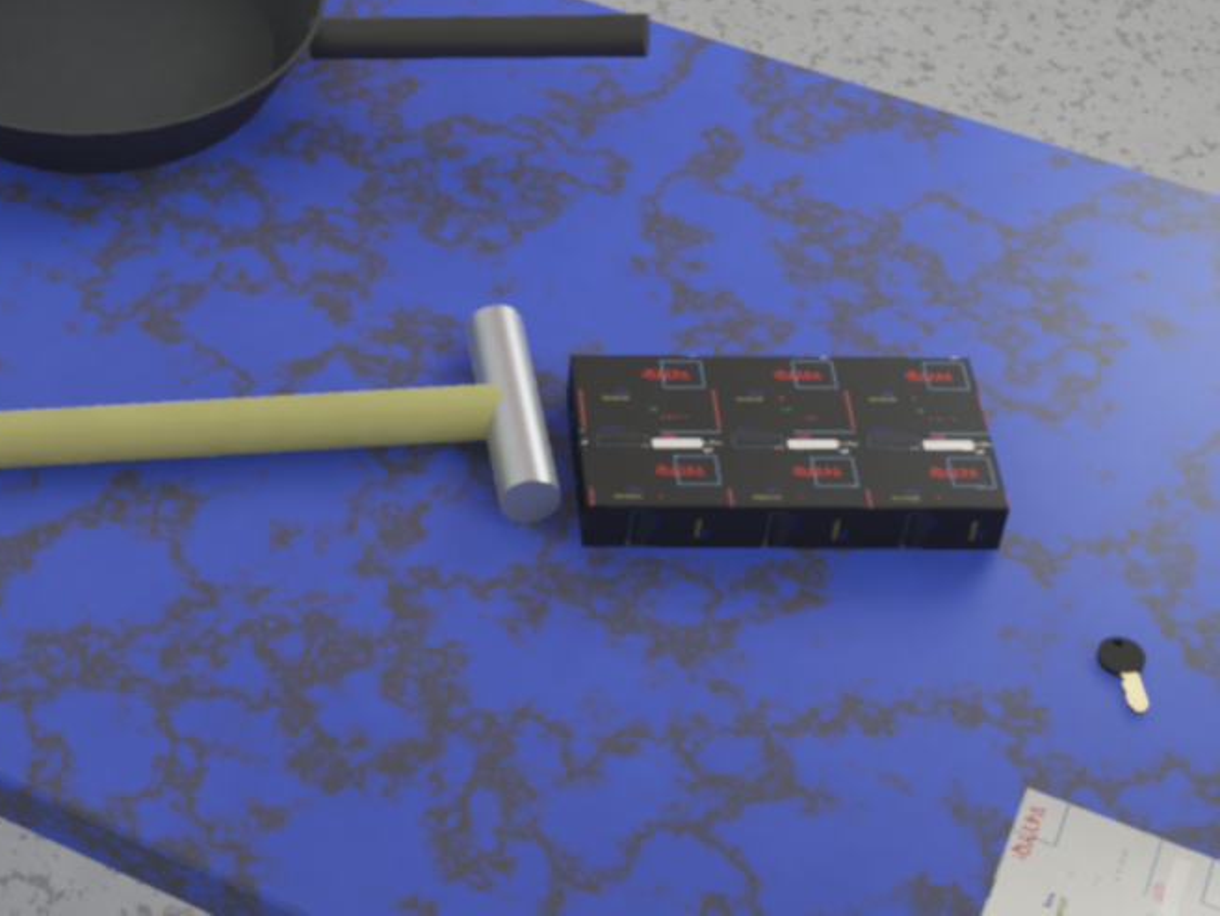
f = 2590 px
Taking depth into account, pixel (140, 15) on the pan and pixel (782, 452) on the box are 45.4 centimetres apart.
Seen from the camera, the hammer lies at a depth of 113.7 centimetres.
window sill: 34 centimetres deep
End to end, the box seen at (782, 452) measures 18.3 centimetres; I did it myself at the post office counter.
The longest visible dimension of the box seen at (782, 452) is 18.3 centimetres.
